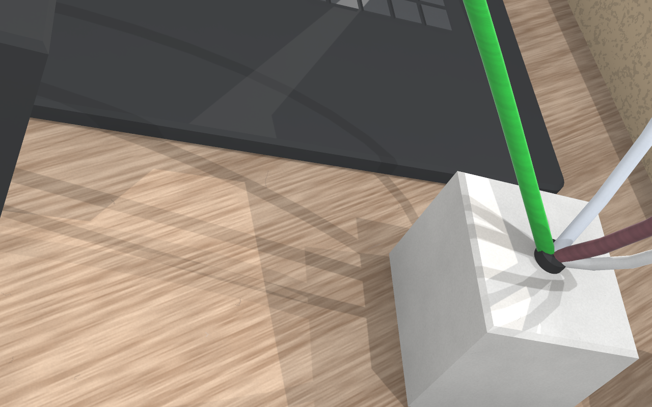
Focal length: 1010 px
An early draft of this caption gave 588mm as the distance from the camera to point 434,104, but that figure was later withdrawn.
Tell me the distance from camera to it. 509mm
